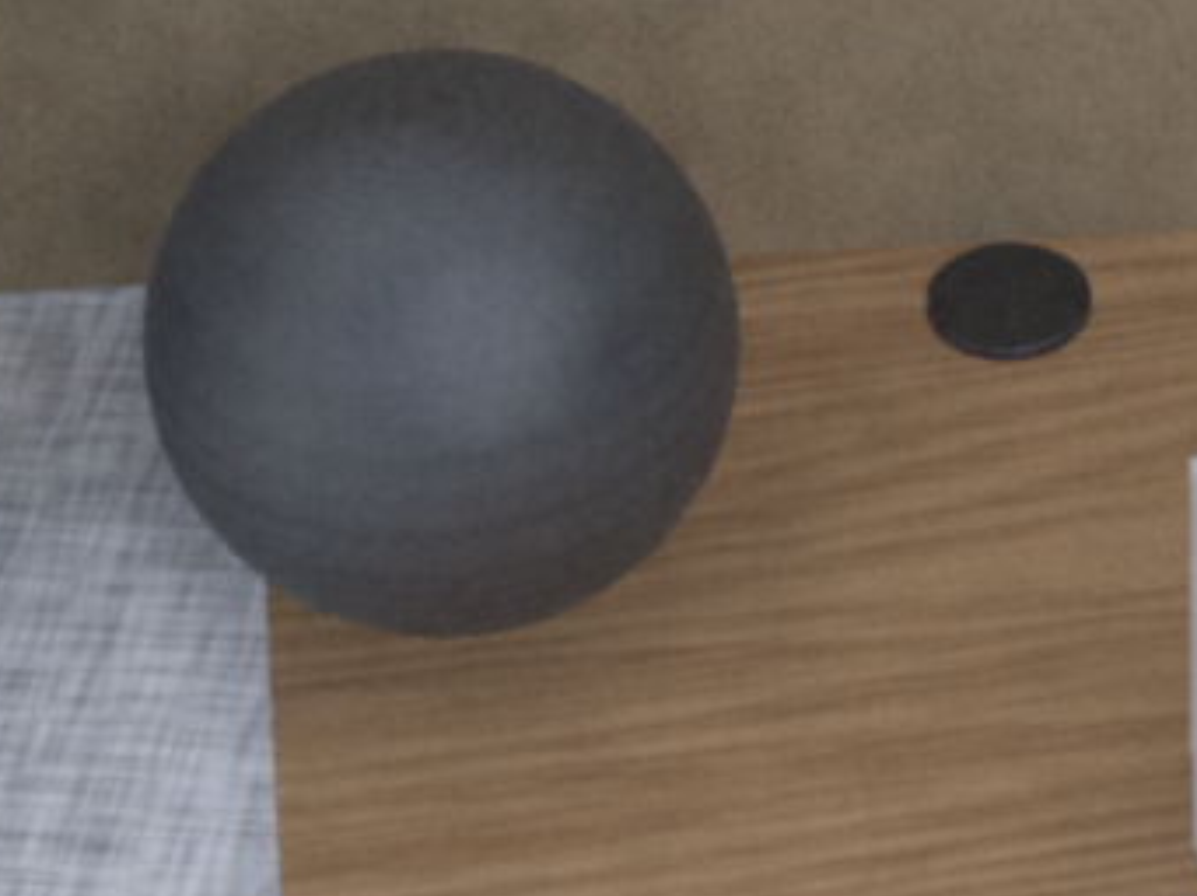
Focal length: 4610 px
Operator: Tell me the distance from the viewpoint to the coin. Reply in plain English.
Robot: It's roughly 22.7 inches from the lens.
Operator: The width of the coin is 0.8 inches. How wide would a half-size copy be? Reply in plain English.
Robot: Going by the figure you gave, it's 0.4 inches.
